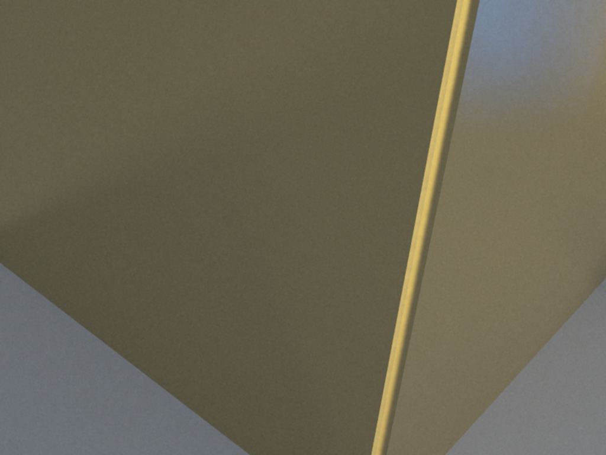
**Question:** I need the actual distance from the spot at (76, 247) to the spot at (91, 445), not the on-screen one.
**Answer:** Around 9.3 cm.

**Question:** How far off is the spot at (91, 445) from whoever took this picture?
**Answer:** Around 57.5 cm.

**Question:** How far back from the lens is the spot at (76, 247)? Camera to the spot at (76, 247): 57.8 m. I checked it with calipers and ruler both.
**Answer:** Roughly 57.8 cm. The 57.8 m figure must have the wrong number or unit.

